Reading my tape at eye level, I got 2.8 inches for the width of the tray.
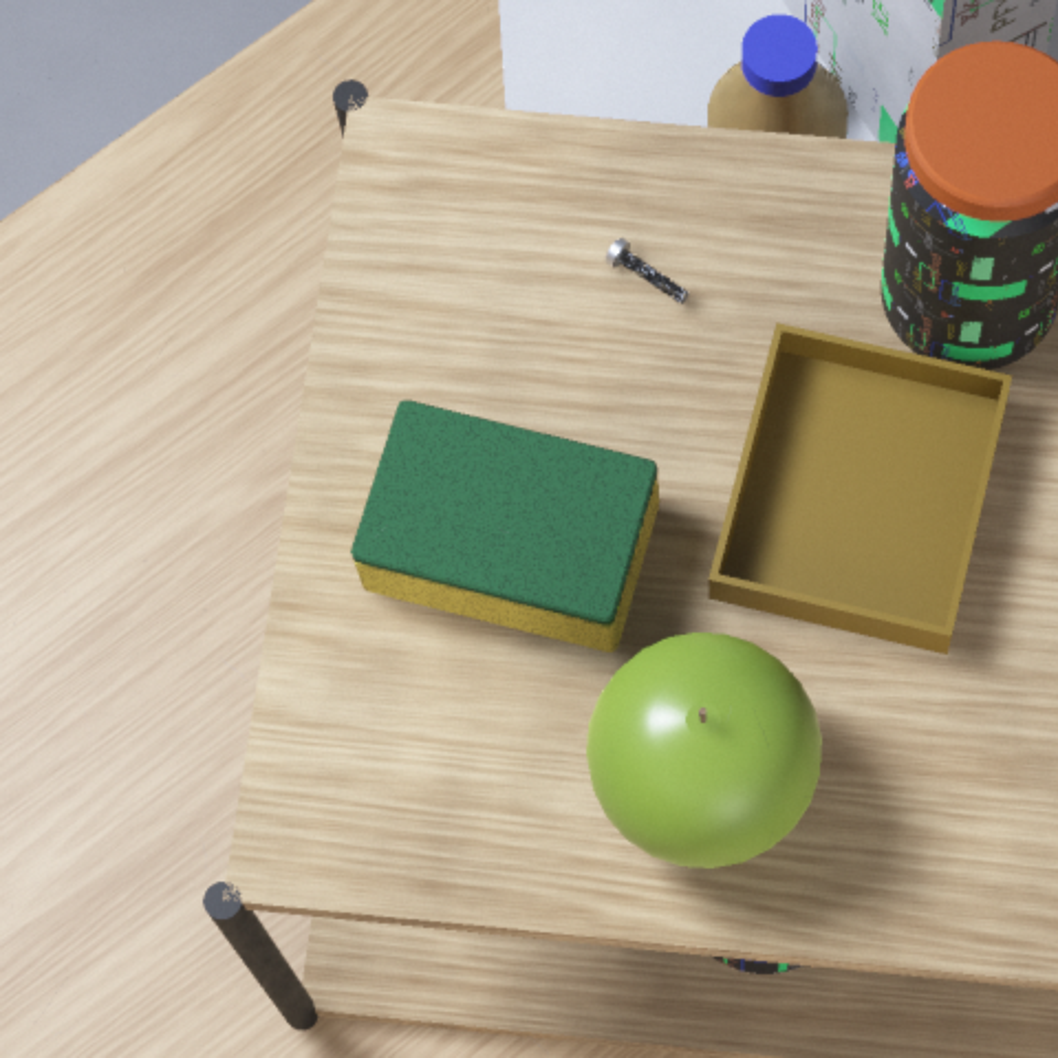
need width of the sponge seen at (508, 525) 2.2 inches.
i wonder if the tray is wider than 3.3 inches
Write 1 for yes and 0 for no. 0
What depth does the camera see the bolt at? 36 inches.
